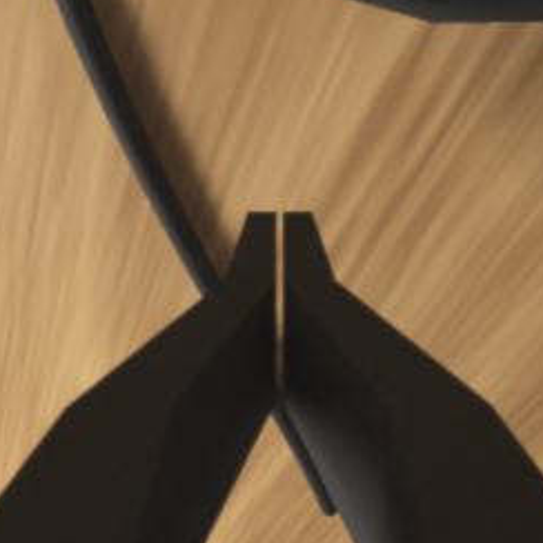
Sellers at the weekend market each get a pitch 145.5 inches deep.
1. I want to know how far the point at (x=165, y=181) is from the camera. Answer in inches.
4.8
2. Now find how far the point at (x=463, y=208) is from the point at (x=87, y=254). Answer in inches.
3.7
